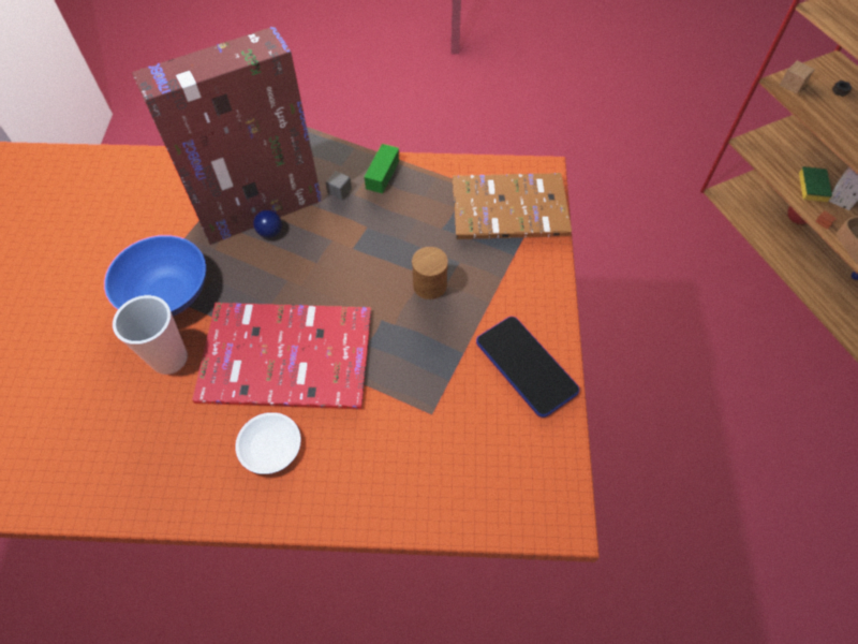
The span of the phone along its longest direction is 146 millimeters.
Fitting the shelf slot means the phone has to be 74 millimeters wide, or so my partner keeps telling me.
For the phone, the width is 72 millimeters.
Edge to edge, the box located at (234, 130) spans 188 millimeters.
